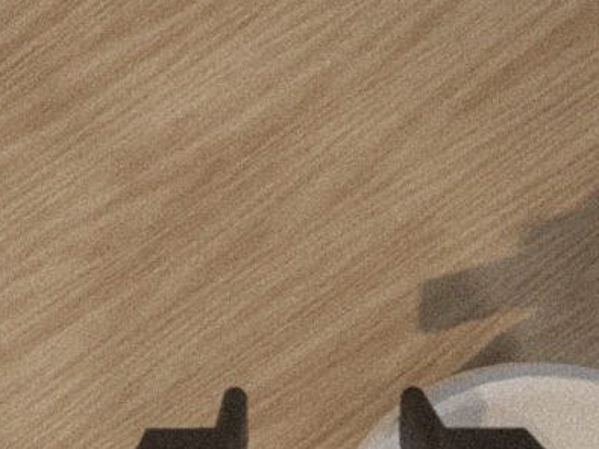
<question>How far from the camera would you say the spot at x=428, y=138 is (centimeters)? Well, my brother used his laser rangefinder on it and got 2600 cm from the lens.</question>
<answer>That 2600 cm doesn't fit this picture. I'd estimate 15.4 cm.</answer>
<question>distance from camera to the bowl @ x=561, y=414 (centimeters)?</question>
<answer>15.4 cm.</answer>
